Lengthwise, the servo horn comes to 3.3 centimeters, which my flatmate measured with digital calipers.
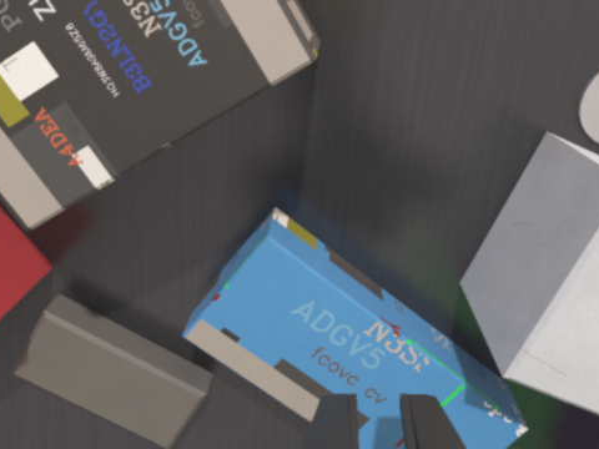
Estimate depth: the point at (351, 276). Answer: around 19.1 centimeters
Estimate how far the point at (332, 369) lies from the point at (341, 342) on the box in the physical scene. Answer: around 1 centimeter
